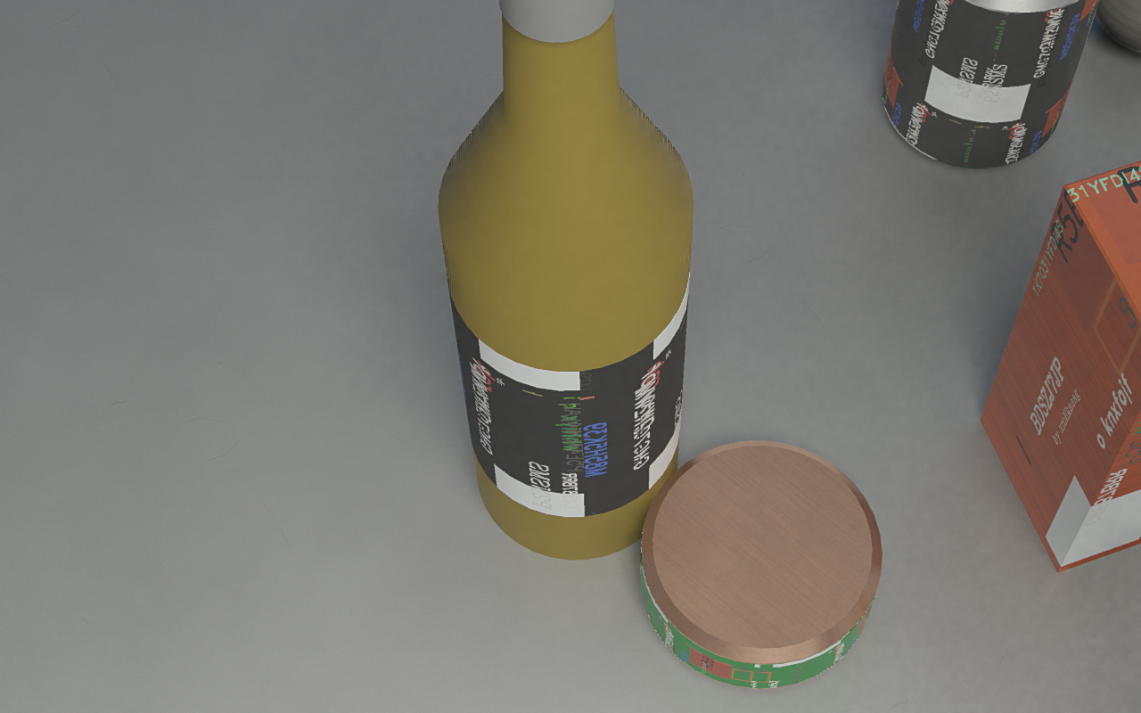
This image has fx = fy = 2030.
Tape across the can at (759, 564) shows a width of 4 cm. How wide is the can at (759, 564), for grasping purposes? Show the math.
Physical size = 4.0 cm (as stated)
So the width is 4.0 cm.
